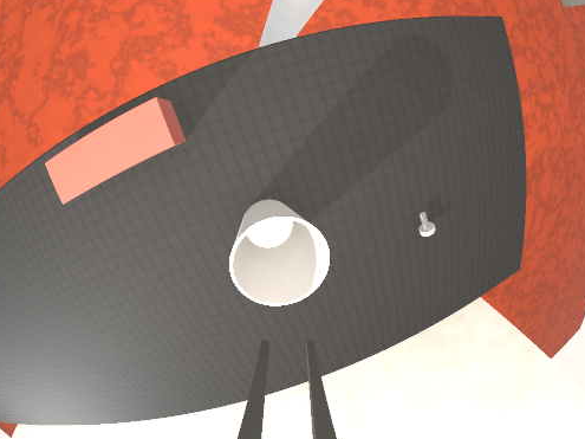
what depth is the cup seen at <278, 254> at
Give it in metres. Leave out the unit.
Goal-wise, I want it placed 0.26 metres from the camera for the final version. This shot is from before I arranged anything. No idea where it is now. 0.34
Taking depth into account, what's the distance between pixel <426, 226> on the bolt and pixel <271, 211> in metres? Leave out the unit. 0.239
